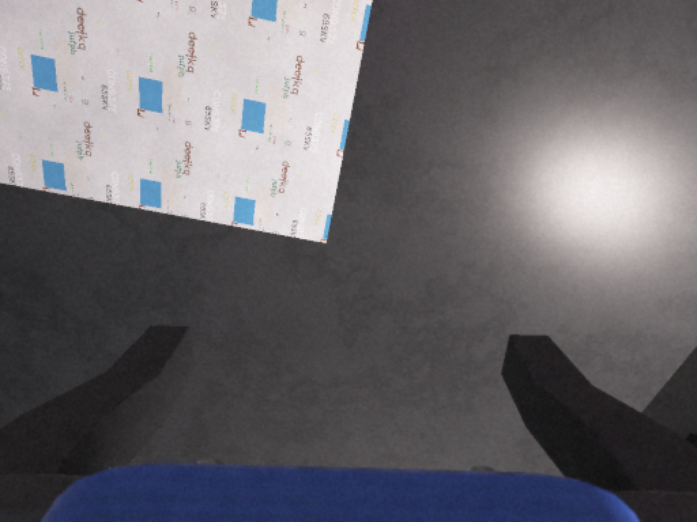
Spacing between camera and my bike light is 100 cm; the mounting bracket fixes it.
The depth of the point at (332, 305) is 39.4 cm.
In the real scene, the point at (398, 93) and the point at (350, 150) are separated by 5.5 cm, point to point.
